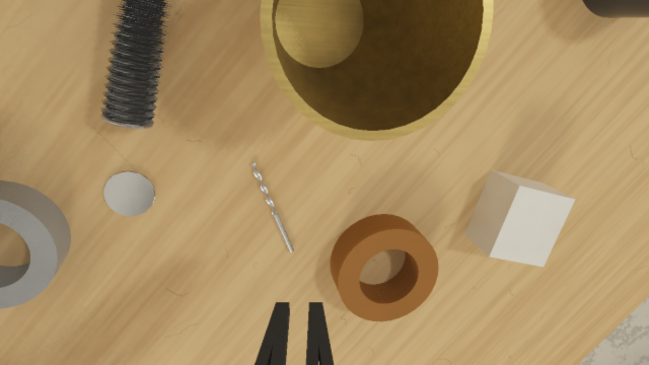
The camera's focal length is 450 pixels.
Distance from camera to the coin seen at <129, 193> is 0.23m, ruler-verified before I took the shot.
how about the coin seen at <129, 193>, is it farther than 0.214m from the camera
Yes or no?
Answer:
Yes
